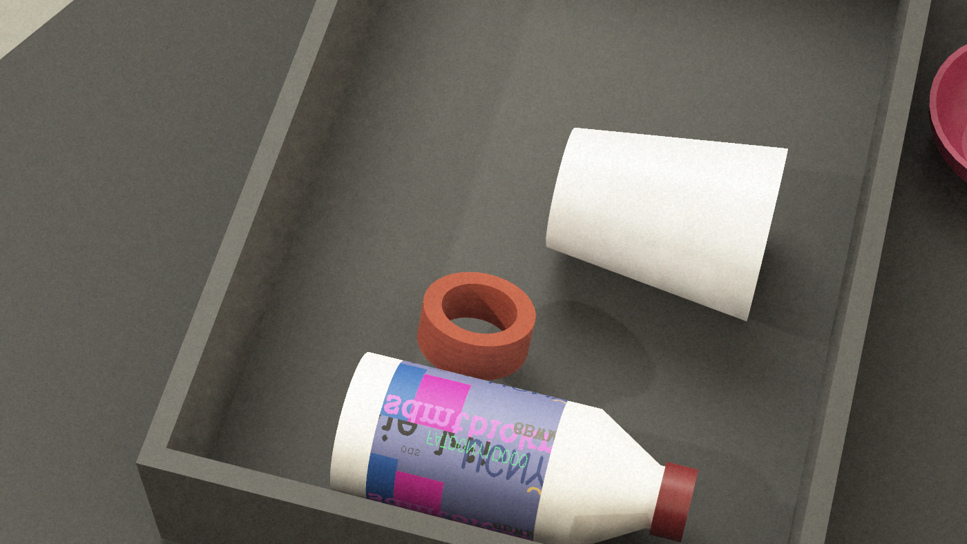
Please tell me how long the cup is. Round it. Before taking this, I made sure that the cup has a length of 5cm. 5cm.
